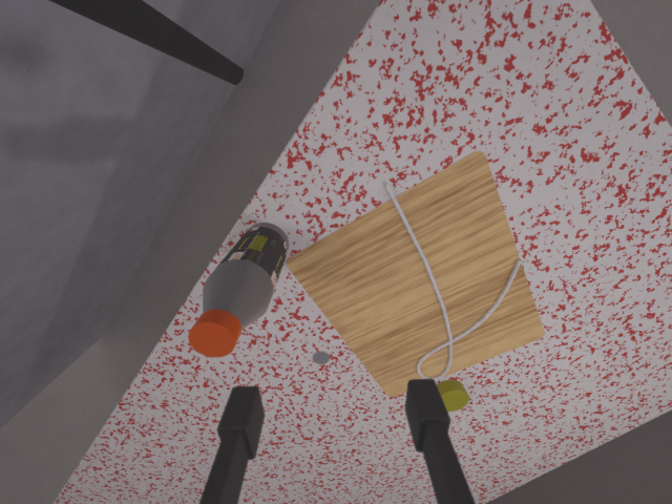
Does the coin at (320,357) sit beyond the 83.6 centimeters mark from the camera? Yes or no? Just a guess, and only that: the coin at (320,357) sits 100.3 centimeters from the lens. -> no
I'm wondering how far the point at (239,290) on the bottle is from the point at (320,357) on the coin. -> approx. 24.1 centimeters
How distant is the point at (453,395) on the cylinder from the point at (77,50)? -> approx. 68.2 centimeters
